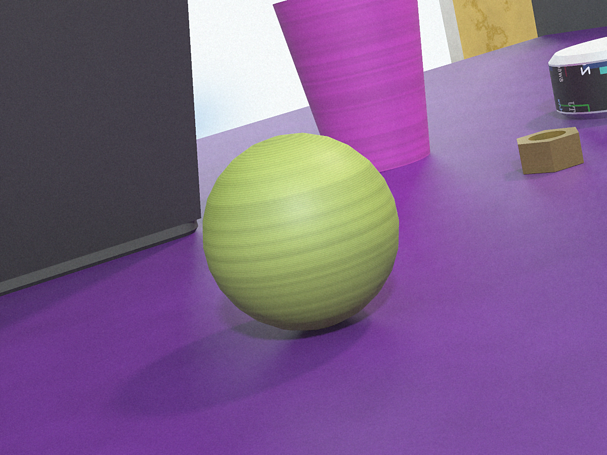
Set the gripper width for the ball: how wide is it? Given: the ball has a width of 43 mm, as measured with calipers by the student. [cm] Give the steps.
Actual size = 4.3 cm (your figure)
Answer: 4.3 cm
